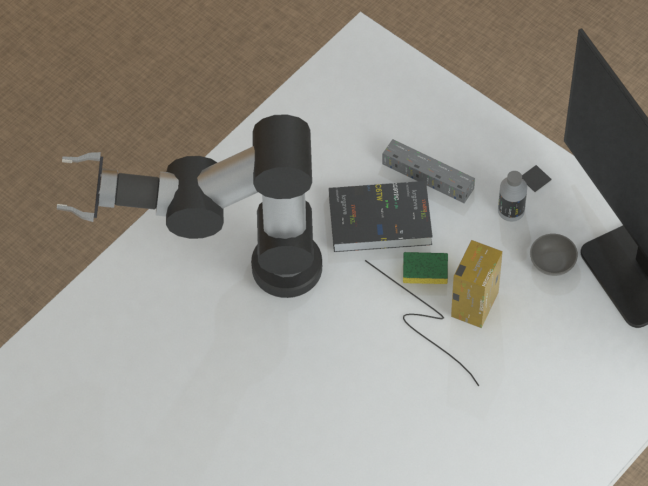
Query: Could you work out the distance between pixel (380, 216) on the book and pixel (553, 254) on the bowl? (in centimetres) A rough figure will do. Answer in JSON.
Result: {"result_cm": 36}
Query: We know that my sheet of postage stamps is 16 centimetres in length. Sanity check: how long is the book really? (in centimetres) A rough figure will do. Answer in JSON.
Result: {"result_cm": 20}
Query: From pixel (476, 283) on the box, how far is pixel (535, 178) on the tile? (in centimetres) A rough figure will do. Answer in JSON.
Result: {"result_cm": 41}
